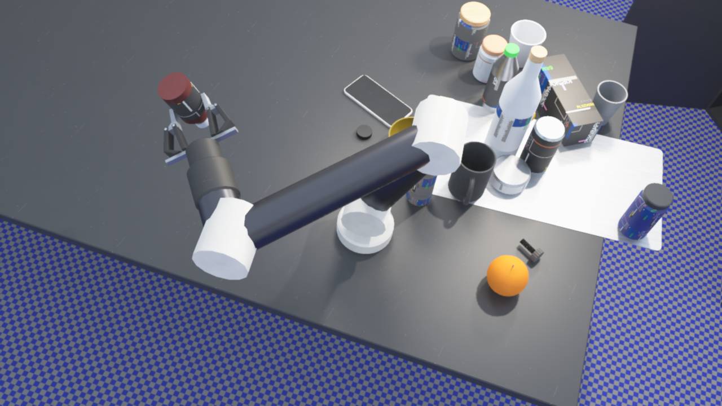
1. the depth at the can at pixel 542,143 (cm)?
141
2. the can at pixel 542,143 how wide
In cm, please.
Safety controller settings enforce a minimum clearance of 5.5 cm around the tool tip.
6
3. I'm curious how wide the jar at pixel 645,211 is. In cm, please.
6
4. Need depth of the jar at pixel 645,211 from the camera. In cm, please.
134
